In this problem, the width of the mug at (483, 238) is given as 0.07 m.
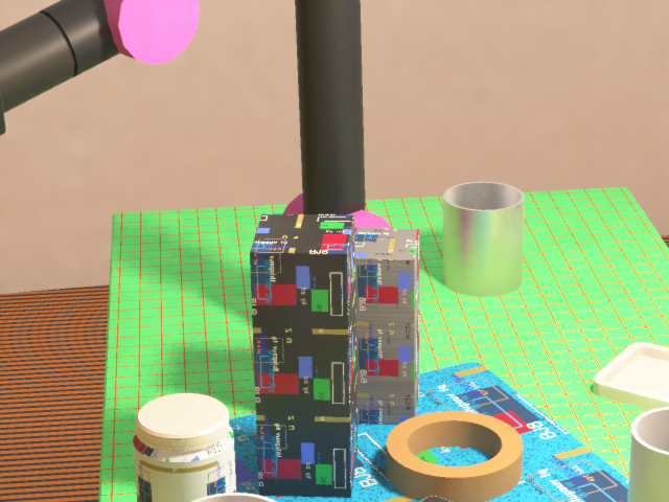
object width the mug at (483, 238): 0.07 m
